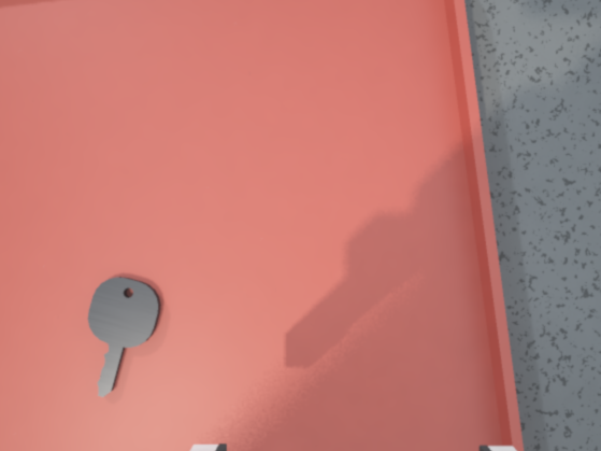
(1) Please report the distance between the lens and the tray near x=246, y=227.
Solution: 19.3 cm
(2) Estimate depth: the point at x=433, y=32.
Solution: 19.4 cm
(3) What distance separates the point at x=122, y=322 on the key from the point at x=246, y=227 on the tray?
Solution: 6.2 cm
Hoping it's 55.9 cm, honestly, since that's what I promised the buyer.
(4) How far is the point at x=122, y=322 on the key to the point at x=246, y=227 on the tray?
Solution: 6.2 cm
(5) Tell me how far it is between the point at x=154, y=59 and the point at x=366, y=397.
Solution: 16.3 cm
